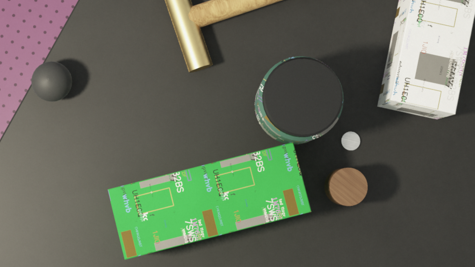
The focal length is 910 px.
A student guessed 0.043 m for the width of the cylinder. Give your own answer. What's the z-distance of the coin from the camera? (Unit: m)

0.98 m

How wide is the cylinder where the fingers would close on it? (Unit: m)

0.045 m

